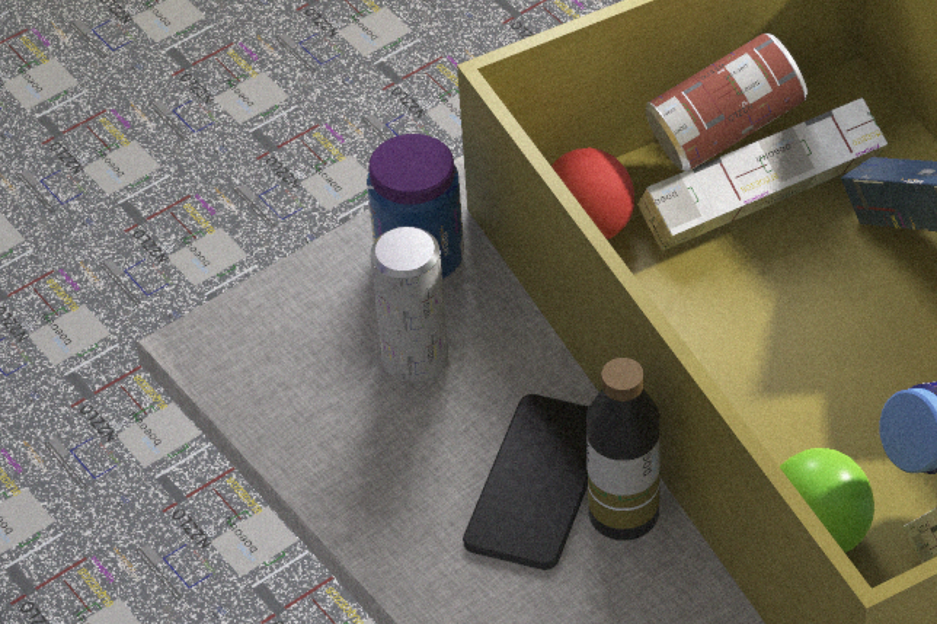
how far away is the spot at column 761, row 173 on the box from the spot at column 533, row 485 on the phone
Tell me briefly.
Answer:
It's about 35 centimeters.
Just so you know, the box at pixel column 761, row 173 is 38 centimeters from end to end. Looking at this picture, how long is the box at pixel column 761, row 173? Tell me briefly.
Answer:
According to the information above, 38 centimeters.
